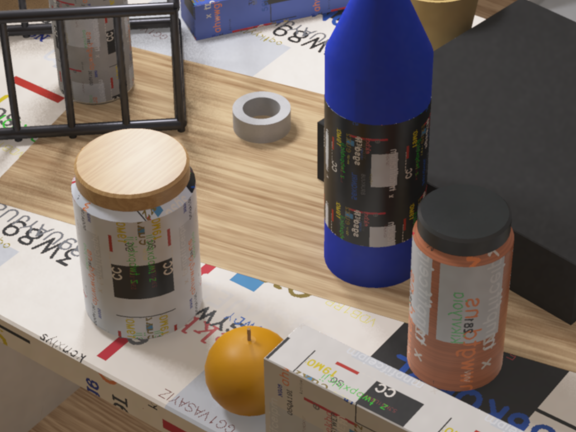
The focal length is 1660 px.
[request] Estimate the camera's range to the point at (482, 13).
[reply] 273.2 centimetres
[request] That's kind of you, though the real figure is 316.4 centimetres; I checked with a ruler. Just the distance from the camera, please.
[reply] 316.4 centimetres
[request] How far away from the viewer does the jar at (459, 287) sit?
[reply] 126.1 centimetres
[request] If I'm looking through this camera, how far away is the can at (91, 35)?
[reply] 160.4 centimetres
